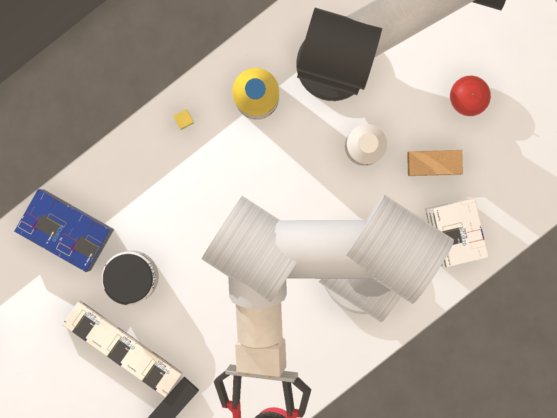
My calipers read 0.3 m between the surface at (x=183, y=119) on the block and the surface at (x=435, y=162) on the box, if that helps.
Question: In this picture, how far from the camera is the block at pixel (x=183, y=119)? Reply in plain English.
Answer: In camera coordinates, the block at pixel (x=183, y=119) has a depth of 2.22 m.

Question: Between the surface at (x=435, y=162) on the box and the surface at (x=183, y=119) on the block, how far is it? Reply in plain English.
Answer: The segment joining the surface at (x=183, y=119) on the block and the surface at (x=435, y=162) on the box has a length of 0.3 m.

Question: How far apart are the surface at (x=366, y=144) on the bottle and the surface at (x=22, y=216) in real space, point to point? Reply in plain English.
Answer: The direct distance between the surface at (x=366, y=144) on the bottle and the surface at (x=22, y=216) works out to 0.41 m.

